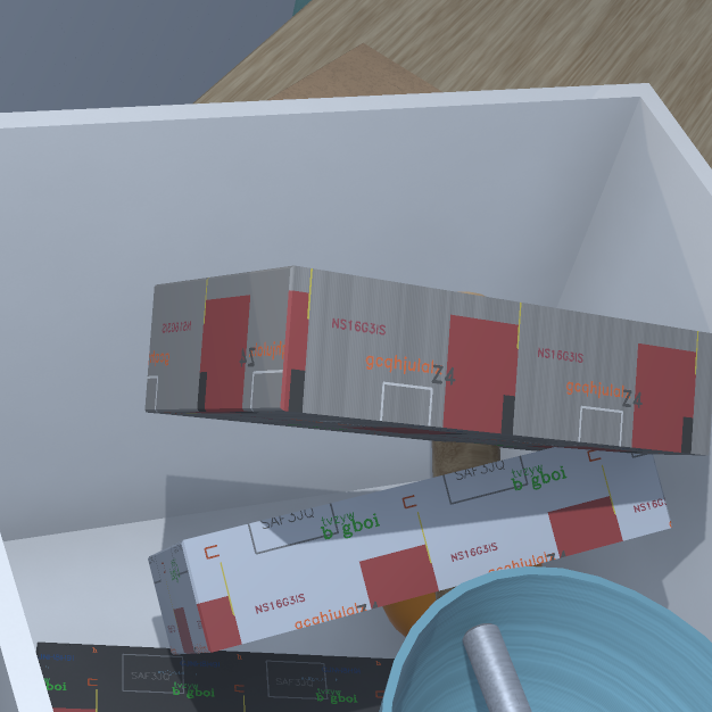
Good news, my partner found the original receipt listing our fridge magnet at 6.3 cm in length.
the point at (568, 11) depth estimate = 113.5 cm
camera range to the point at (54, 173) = 59.9 cm
